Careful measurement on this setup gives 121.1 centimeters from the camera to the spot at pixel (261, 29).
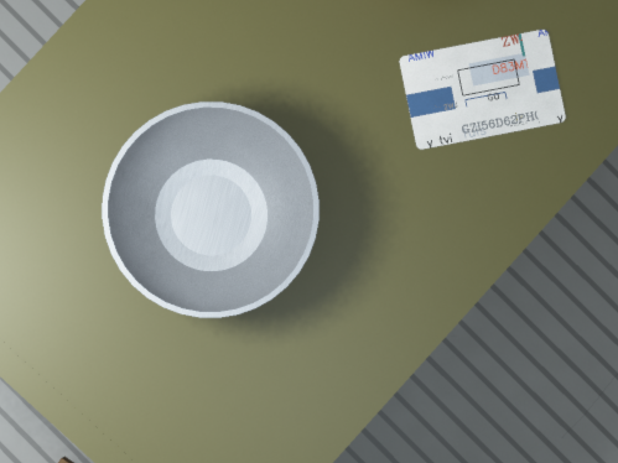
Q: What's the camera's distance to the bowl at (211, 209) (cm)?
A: 119.9 centimeters
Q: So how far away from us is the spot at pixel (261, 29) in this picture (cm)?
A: 121.1 centimeters
